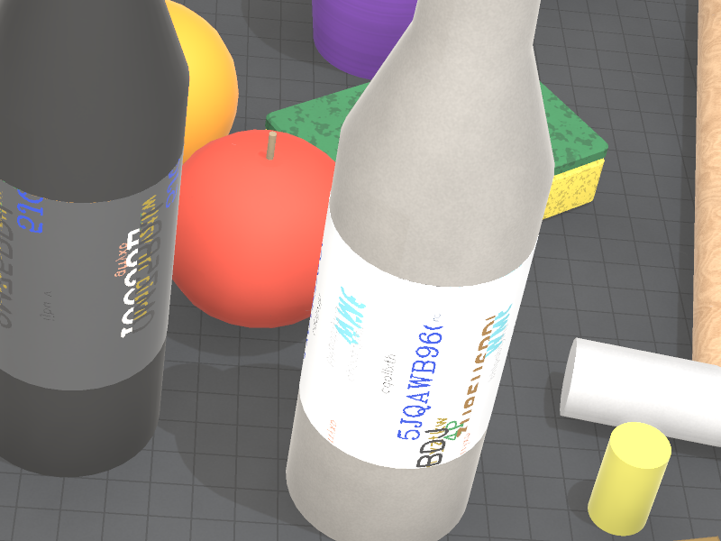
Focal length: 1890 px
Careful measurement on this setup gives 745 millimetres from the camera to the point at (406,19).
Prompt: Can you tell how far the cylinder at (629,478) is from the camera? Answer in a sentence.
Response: It's 591 millimetres away.

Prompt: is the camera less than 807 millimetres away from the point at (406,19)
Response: yes

